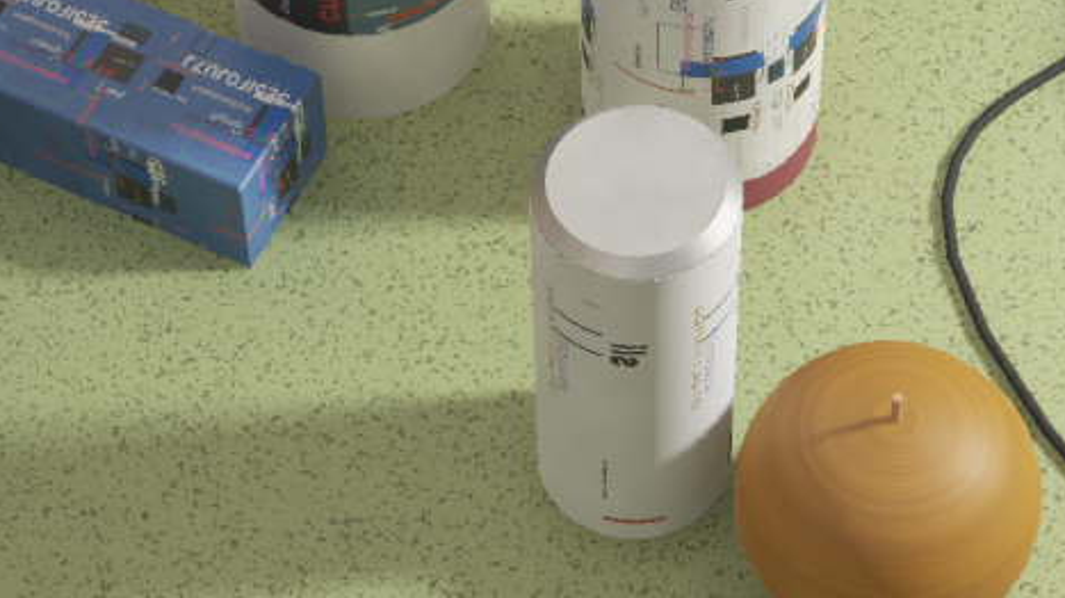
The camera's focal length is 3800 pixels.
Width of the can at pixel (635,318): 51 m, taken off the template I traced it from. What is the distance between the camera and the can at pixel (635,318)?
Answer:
939 millimetres
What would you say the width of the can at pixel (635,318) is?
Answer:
About 51 millimetres, going by the photo. Is 51 m a typo?
